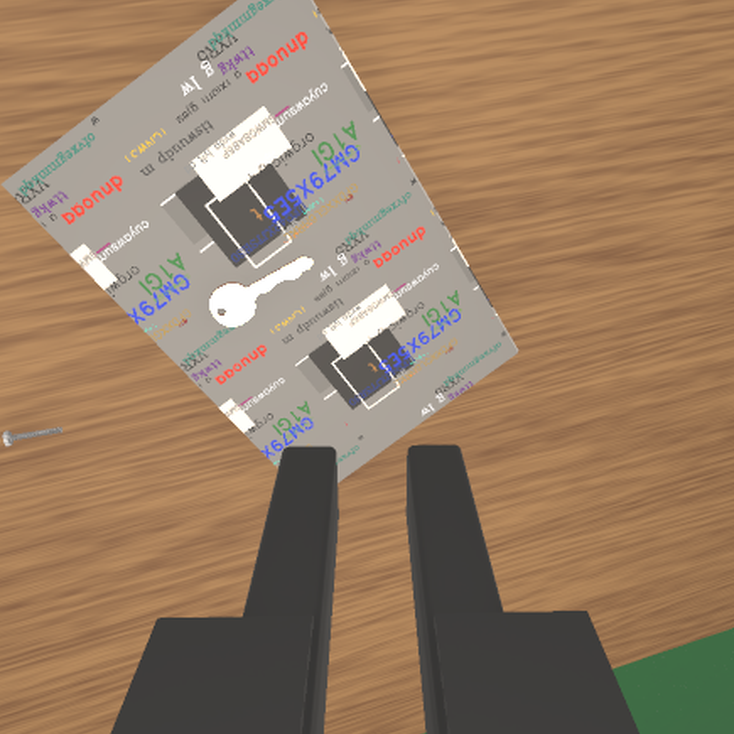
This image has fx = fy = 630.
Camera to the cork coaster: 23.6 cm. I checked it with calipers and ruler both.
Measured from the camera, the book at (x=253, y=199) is 28 cm away.
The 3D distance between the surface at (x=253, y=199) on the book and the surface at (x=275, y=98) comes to 4.2 cm.
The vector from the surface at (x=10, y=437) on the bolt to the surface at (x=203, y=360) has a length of 10.2 cm.
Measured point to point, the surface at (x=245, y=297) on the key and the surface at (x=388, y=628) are 26.1 cm apart.
